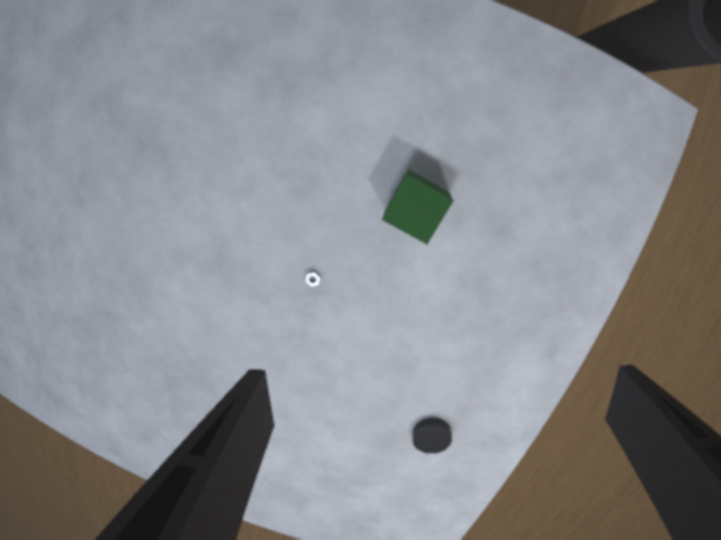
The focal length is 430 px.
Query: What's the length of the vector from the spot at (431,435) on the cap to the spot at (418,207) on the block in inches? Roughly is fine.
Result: Roughly 11 inches
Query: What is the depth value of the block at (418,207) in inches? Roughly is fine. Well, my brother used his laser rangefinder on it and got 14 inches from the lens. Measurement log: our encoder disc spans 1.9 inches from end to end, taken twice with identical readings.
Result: 14 inches
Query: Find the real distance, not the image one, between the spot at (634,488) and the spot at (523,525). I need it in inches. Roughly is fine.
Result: Roughly 18 inches
